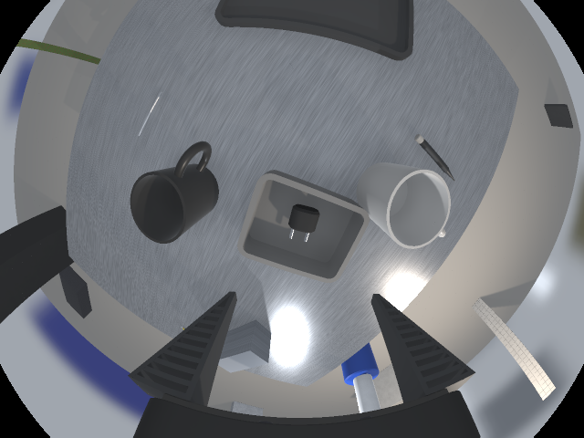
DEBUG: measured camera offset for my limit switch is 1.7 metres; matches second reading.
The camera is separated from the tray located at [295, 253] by 0.271 metres.
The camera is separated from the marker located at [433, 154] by 0.218 metres.
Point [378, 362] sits 1.704 metres from the camera.
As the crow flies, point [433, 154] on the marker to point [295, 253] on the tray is 0.236 metres.
